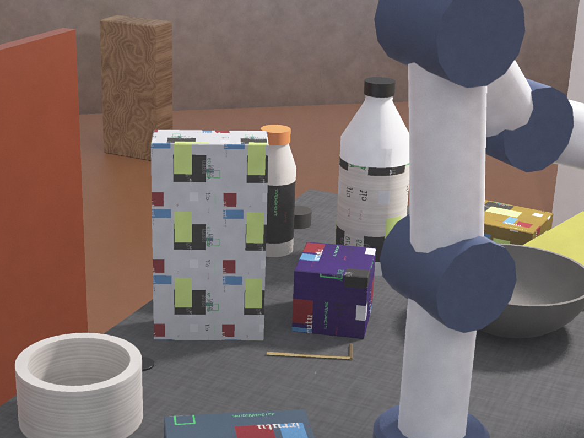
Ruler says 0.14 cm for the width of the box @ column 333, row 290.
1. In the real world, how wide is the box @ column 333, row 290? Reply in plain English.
0.14 cm can't be right. It looks like about 7.1 cm.
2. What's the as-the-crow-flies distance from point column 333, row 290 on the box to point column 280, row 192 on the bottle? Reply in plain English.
It's about 18.8 cm.
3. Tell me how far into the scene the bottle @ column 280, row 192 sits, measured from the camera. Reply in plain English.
It's 110.5 cm away.
